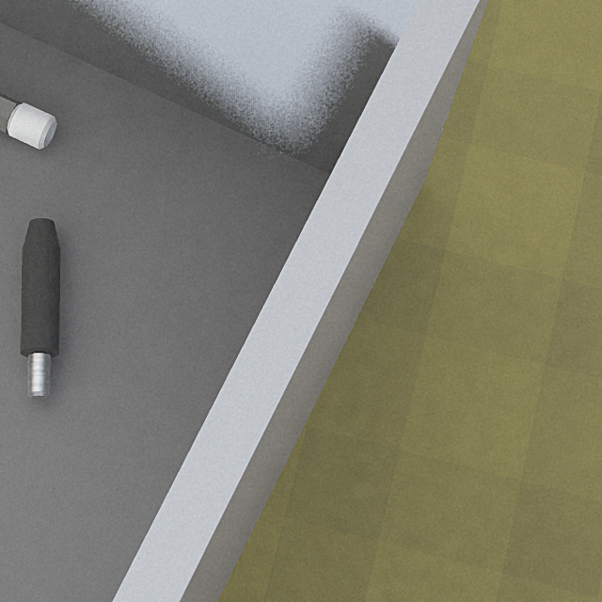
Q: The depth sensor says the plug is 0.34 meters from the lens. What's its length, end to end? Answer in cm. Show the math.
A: Distance from the camera ≈ 34.0 cm (your figure)
Opposite edges: (38, 399), (42, 218)
Apparent size = √((42 - 38)² + (399 - 218)²) = 181 px
Focal length ≈ 1740 px
Physical size = distance from the camera × apparent size / focal length = 34.0 × 181 / 1740 = 3.5 cm
